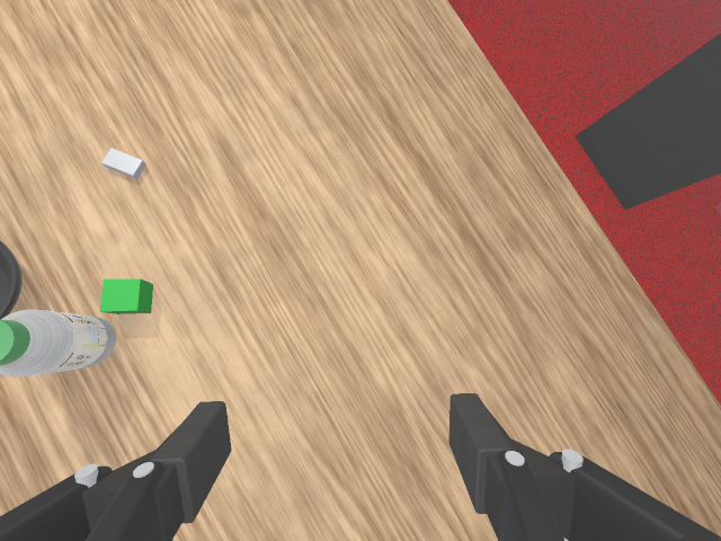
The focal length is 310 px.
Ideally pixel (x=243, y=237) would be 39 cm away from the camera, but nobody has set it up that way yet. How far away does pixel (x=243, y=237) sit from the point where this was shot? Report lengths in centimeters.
34.3 cm
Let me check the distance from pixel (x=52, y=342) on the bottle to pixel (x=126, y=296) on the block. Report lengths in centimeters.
6.6 cm
